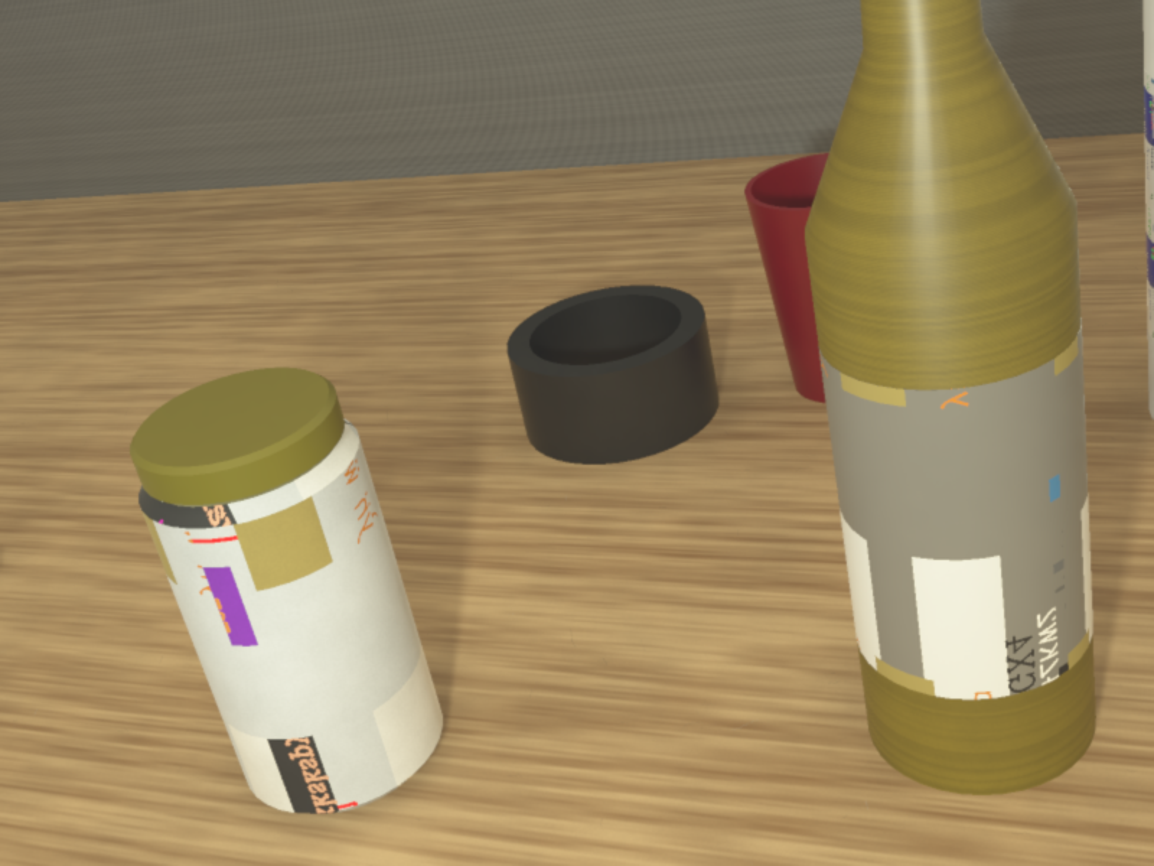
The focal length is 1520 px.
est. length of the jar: 158 mm
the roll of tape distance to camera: 705 mm
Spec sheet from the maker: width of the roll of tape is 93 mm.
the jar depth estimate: 476 mm
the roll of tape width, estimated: 93 mm
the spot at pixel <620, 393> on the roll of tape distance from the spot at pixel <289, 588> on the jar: 243 mm
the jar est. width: 70 mm
